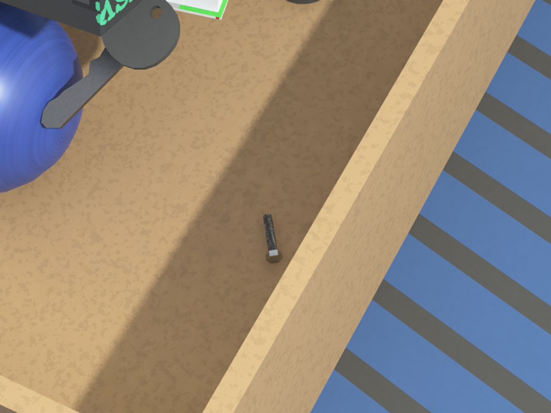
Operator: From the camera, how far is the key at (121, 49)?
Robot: 18.9 inches
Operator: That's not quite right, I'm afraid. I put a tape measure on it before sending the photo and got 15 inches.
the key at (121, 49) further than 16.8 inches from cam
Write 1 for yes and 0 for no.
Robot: 0
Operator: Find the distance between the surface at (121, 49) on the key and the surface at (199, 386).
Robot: 3.3 inches
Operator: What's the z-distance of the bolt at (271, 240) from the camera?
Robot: 15.8 inches
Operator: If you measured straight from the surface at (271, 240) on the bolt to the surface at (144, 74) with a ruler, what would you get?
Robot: 2.6 inches
